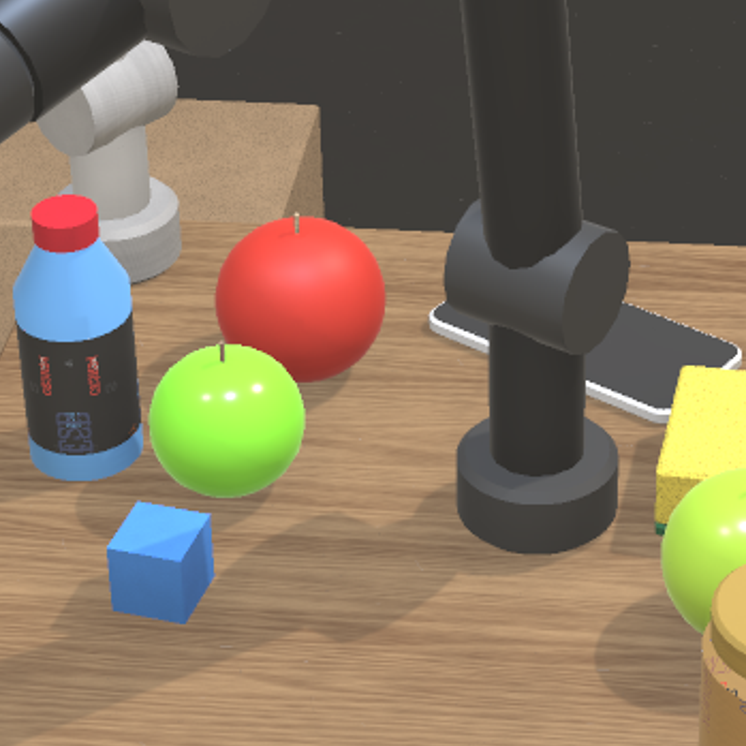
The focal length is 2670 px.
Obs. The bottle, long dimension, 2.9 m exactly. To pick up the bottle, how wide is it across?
About 0.05 m.
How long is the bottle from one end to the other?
Roughly 0.14 m. The 2.9 m figure must have the wrong number or unit.
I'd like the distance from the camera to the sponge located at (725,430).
About 1.22 m.
